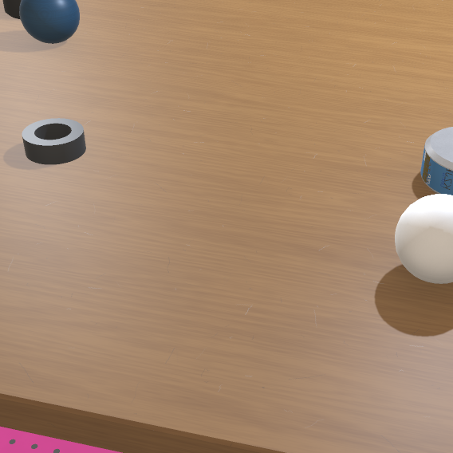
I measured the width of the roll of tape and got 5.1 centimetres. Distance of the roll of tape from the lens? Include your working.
Actual size = 5.1 cm, as given
Opposite edges: (24, 145), (84, 137)
Size in the image = sqrt((84 - 24)**2 + (145 - 137)**2) = 61 px
Focal length ~ 760 px
Distance from the camera = focal length * actual size / size in the image = 760 * 5.1 / 61 = 63.5 cm
